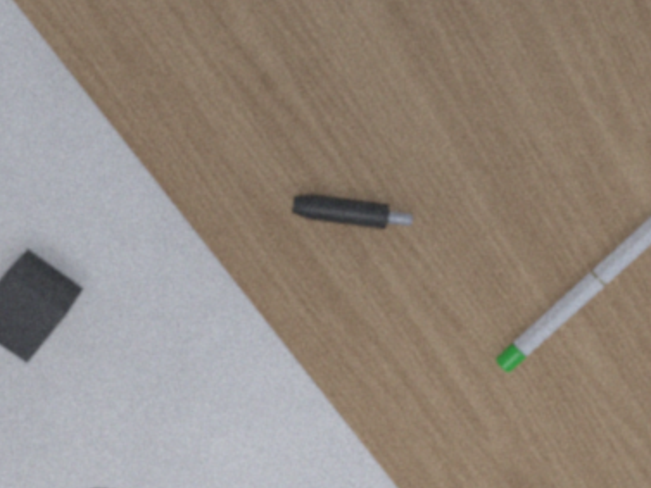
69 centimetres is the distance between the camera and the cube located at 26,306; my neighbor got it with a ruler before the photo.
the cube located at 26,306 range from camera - 69 centimetres
